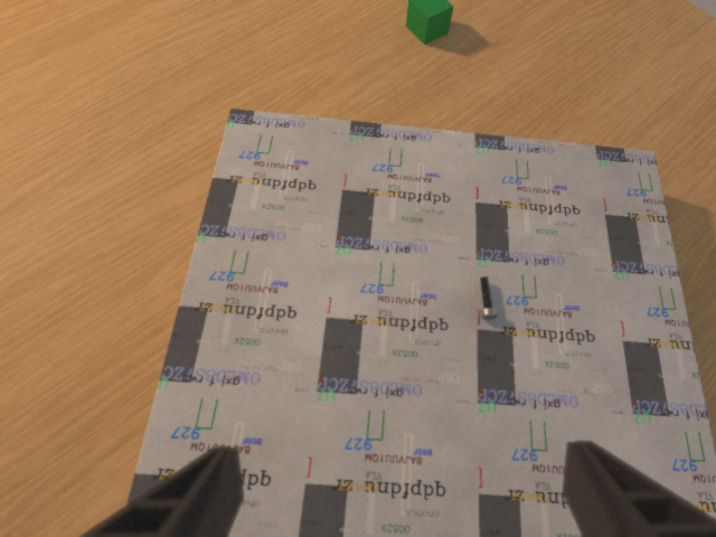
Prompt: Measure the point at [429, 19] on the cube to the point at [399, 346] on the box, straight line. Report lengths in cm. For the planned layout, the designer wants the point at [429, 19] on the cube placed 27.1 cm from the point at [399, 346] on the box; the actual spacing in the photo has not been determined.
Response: Around 21.7 cm, point to point.

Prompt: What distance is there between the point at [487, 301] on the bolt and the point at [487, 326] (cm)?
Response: About 1.1 cm.

